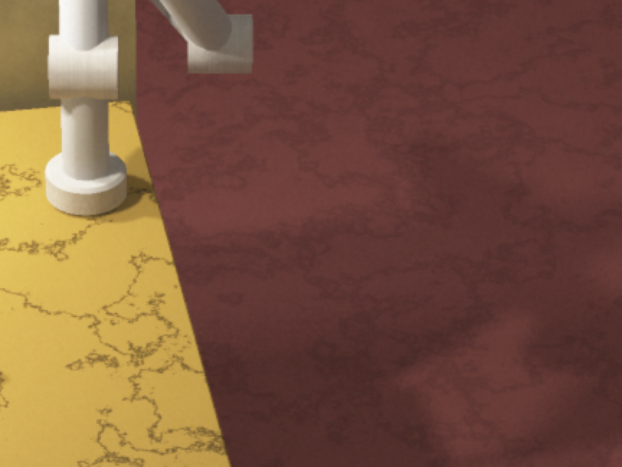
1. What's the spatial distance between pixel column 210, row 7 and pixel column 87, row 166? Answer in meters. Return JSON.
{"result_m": 0.24}
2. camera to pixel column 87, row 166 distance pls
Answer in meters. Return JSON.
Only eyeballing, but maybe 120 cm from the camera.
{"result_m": 3.29}
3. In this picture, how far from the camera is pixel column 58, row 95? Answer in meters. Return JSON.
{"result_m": 3.24}
